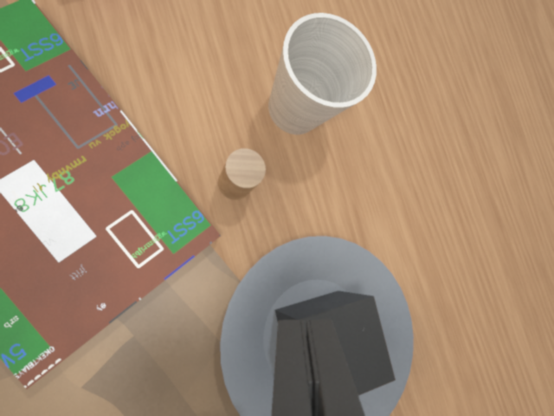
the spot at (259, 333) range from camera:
0.259 m.
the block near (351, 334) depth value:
0.223 m.
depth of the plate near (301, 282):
0.277 m.
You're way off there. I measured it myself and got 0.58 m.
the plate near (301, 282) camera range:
0.58 m.
